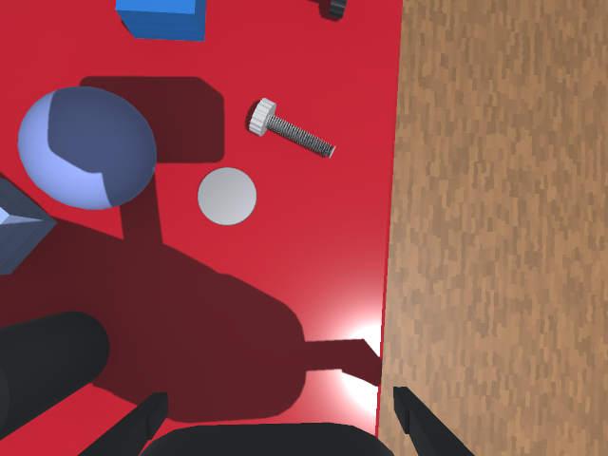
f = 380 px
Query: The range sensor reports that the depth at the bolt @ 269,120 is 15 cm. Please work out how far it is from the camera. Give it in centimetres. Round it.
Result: Using the given value, 15 cm.
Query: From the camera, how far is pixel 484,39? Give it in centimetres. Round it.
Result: That's 84 cm.
